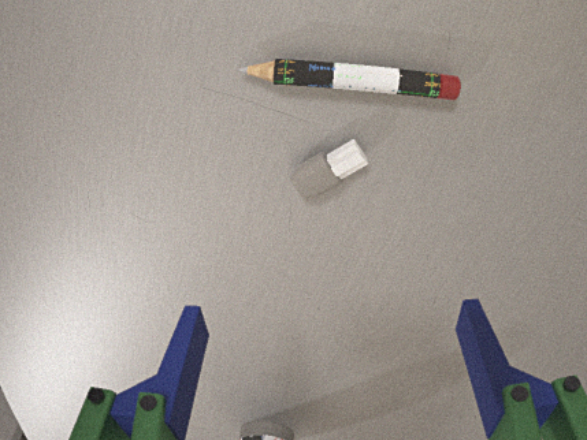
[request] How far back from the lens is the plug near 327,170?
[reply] roughly 190 mm
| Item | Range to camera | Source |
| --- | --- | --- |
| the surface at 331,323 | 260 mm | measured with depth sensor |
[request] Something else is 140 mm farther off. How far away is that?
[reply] 400 mm
